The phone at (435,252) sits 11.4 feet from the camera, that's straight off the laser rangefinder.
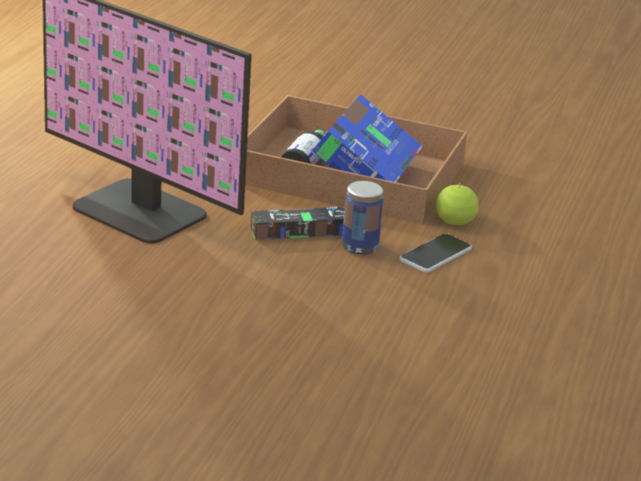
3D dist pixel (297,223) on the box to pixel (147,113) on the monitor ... 1.3 feet
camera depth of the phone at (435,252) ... 11.4 feet
